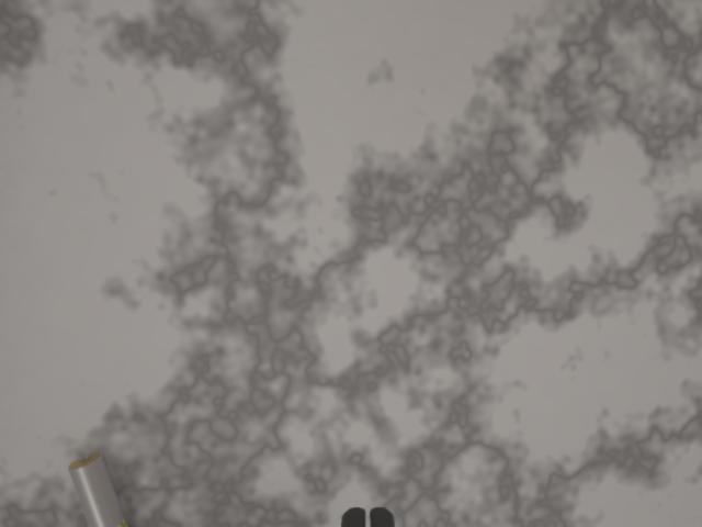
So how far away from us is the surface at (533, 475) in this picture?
9.1 inches.
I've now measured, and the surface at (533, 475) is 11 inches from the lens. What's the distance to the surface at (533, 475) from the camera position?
11 inches.
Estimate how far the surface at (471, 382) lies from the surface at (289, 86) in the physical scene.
5.6 inches.
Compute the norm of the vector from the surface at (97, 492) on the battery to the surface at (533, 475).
7 inches.
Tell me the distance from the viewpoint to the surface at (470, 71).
10.3 inches.
